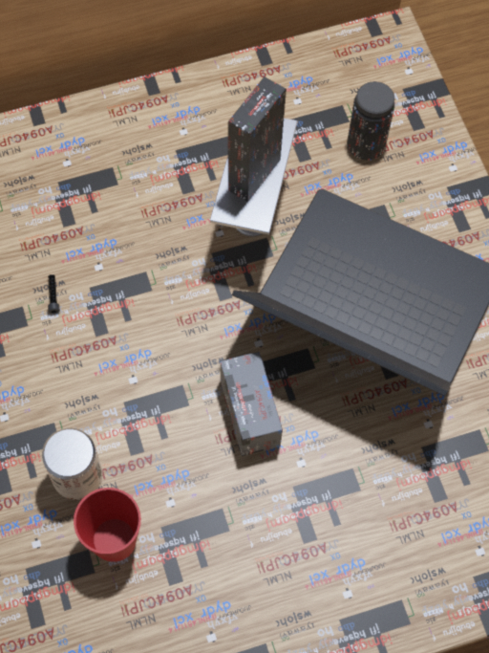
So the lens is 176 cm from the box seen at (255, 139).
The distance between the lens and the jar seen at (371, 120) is 202 cm.
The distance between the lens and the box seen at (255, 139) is 176 cm.
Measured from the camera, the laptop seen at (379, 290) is 202 cm away.
